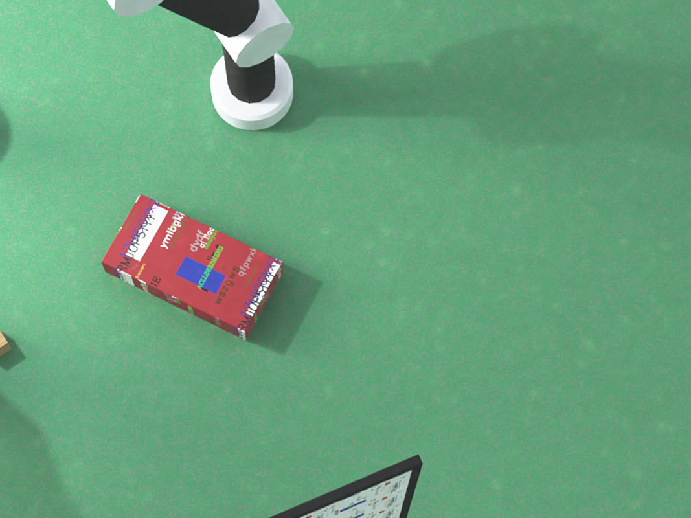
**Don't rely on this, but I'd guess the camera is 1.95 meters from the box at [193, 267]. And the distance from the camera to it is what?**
around 1.76 meters

